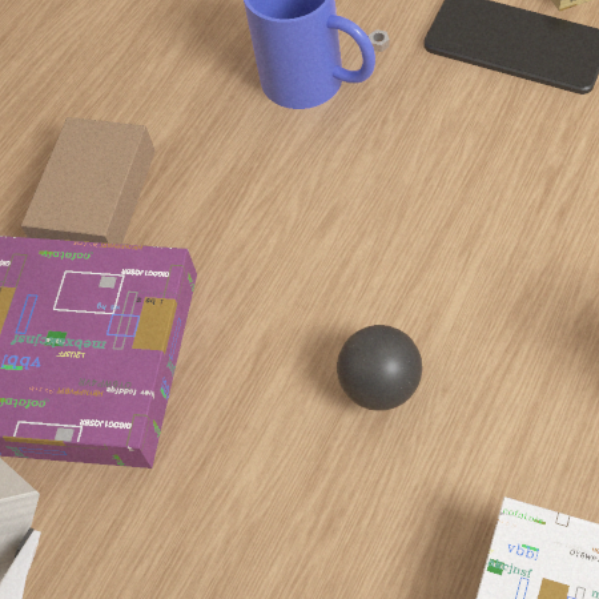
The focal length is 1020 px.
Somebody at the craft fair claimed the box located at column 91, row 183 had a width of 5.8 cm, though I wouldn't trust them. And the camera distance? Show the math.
True size ≈ 7.0 cm
Edges: (46, 167), (137, 199)
Size in the image = √((137 - 46)² + (199 - 167)²) = 96 px
Depth = focal length × true size / size in the image = 1020 × 7.0 / 96 = 74.4 cm
